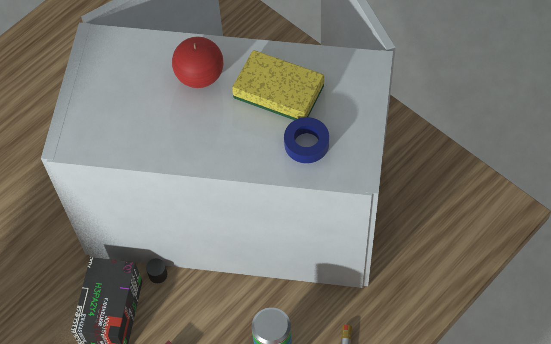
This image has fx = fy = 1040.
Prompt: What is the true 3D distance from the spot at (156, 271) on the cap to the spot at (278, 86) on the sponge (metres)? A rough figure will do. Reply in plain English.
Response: Approximately 0.4 metres.

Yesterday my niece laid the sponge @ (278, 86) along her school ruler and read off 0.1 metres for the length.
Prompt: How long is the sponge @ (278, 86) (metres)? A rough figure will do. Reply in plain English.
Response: 0.1 metres end to end.

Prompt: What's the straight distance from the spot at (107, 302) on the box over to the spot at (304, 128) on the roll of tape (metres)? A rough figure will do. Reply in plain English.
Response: I get 0.4 metres.

